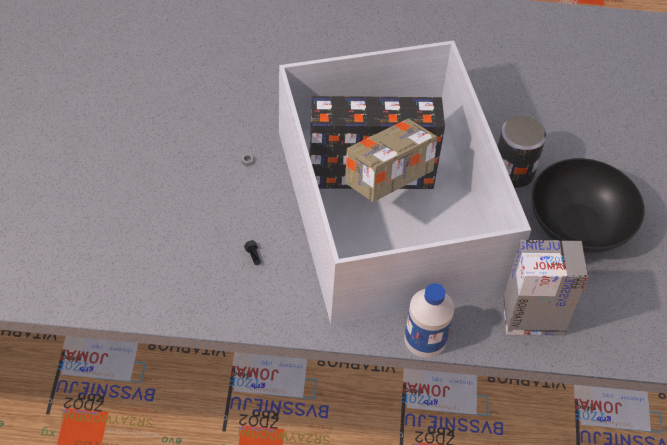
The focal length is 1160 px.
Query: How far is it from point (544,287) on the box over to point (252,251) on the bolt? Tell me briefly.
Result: ~0.47 m
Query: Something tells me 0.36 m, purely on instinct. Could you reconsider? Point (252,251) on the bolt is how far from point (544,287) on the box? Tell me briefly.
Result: Somewhere around 0.47 m.
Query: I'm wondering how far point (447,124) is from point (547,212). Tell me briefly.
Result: Straight line: 0.24 m.
